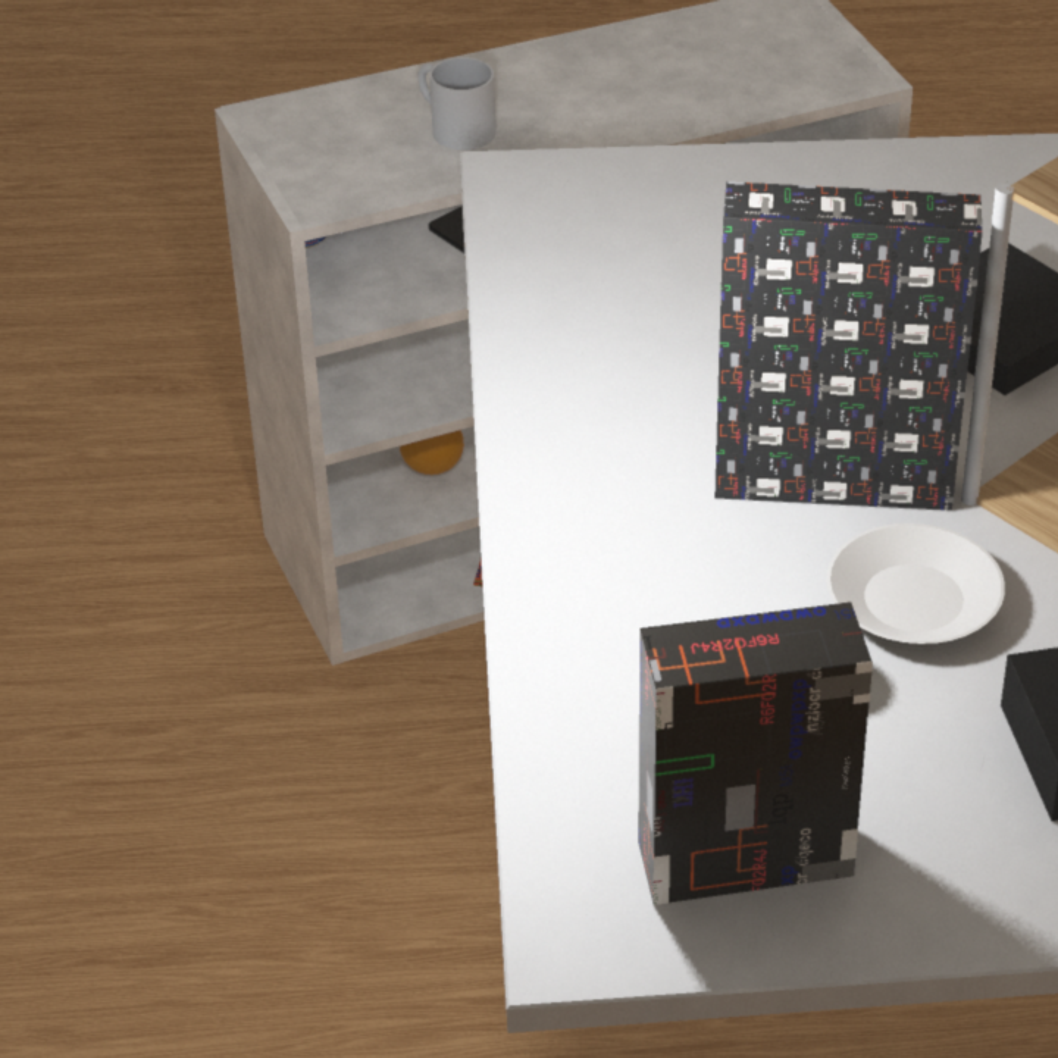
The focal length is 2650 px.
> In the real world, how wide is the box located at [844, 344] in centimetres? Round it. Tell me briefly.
Looks like 20 centimeters.
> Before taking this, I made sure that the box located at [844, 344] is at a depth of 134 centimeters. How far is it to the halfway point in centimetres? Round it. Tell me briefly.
That would be 67 centimeters.
